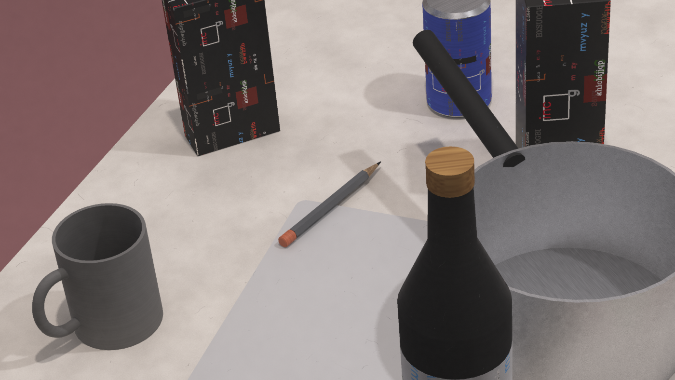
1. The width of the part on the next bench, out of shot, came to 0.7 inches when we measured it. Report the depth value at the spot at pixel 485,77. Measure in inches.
56.1
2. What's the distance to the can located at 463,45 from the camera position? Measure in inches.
54.7
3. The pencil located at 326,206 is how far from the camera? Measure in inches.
52.3
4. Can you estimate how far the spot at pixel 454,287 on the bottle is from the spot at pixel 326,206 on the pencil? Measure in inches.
16.8
